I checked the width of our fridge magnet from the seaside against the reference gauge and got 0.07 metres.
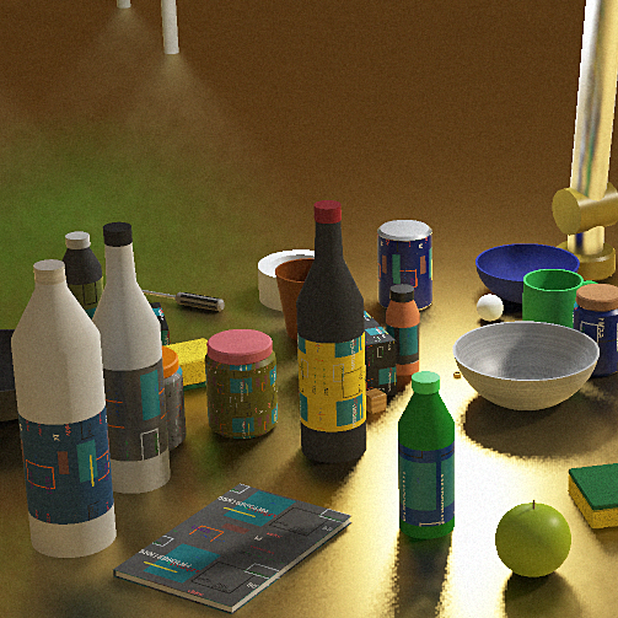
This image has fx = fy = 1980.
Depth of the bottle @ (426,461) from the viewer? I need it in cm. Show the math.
Physical size ≈ 5.8 cm
Edges: (398, 455), (453, 455)
Apparent size = 453 - 398 = 55 px
Depth = focal length * physical size / apparent size = 1980 * 5.8 / 55 = 208.8 cm
